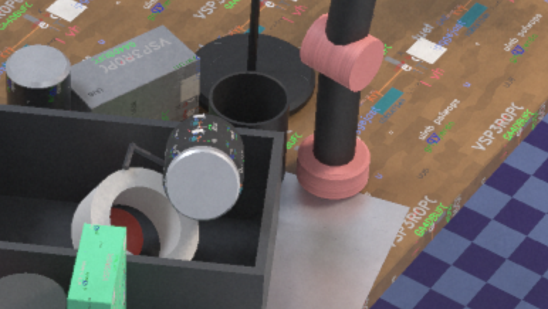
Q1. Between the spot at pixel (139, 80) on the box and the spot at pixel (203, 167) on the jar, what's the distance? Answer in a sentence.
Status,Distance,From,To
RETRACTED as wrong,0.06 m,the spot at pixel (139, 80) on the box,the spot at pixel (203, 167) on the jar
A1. A string stretched from the spot at pixel (139, 80) on the box to the spot at pixel (203, 167) on the jar would measure 0.27 m.

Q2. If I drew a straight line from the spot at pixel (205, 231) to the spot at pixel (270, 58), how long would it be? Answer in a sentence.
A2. Going straight from the spot at pixel (205, 231) to the spot at pixel (270, 58) covers 0.26 m.

